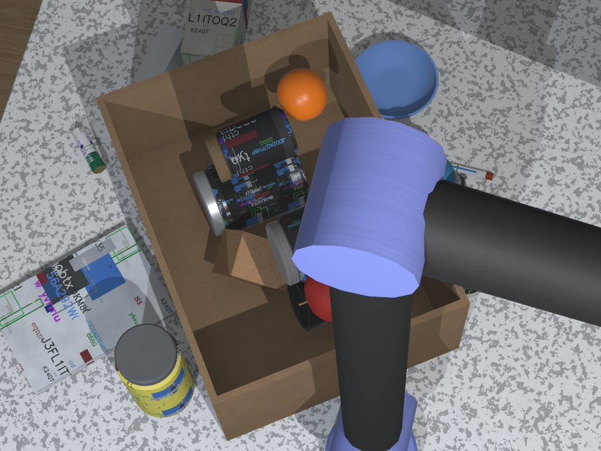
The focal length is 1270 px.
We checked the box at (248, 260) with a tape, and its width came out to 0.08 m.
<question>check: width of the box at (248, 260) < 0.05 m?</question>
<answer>No</answer>
